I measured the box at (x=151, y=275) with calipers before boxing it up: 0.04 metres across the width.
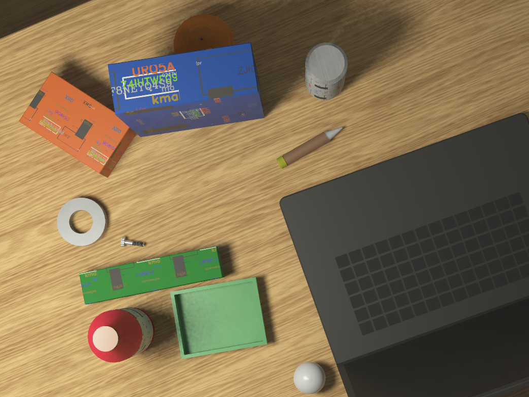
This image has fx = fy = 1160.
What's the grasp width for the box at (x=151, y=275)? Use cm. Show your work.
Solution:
Real span ≈ 4.0 cm (from the question)
So the width is 4.0 cm.
